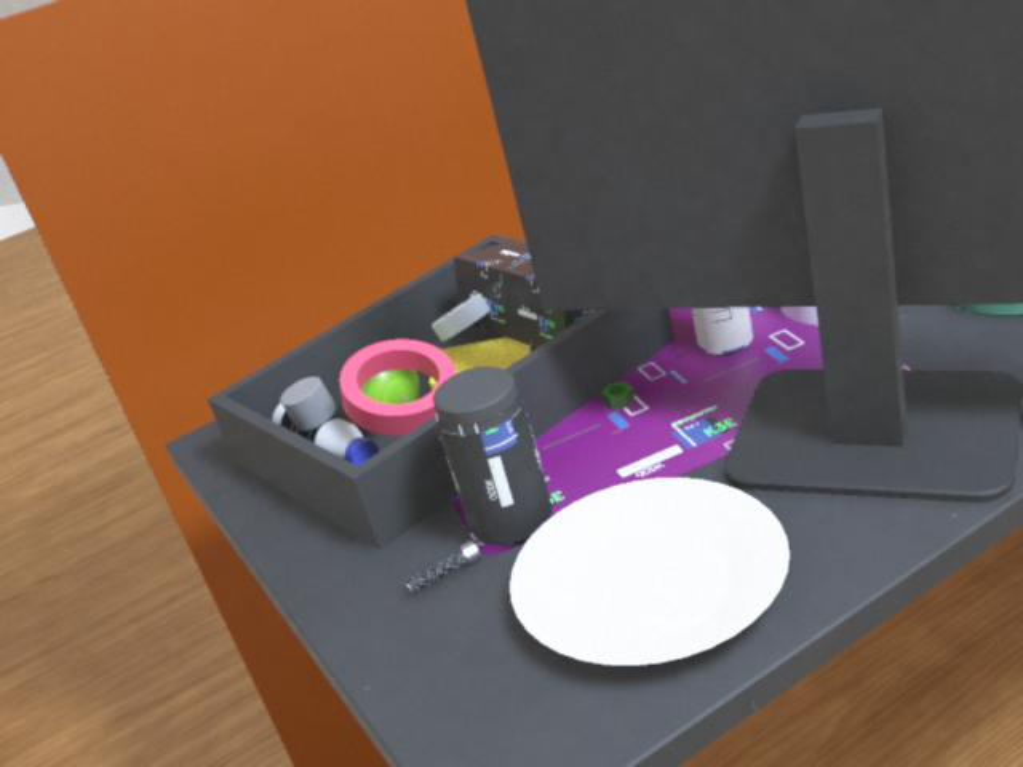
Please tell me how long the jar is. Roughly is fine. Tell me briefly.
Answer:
15 centimetres, roughly.
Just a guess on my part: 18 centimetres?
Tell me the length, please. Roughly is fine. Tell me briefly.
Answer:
About 15 centimetres, I think.
